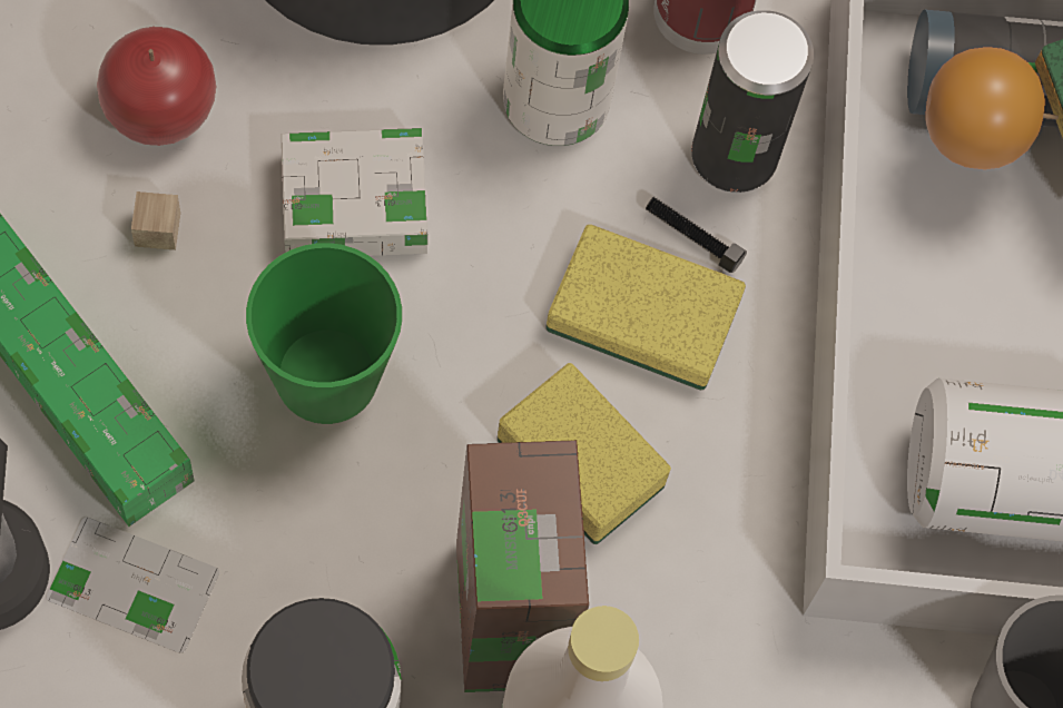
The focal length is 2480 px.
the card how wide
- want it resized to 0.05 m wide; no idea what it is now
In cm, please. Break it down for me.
Distance ~ 141.3 cm
Opposite edges: (116, 626), (150, 541)
Span in the image = sqrt((150 - 116)**2 + (626 - 541)**2) = 92 px
True span = distance * span in the image / focal length = 141.3 * 92 / 2480 = 5.2 cm
